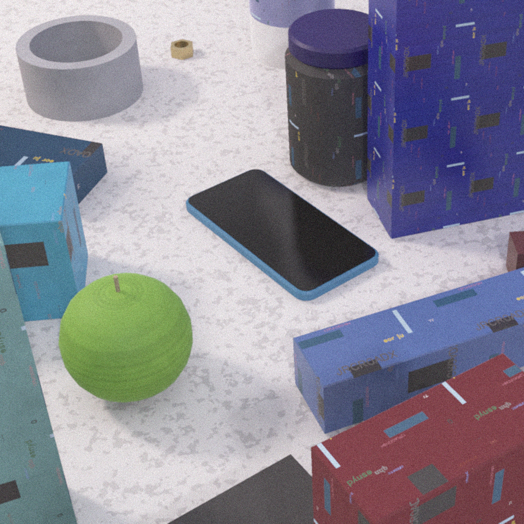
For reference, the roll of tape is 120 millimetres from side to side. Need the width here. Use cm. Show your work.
Physical size ≈ 12.0 cm (your figure)
There's nothing to calculate: the width is 12.0 cm.
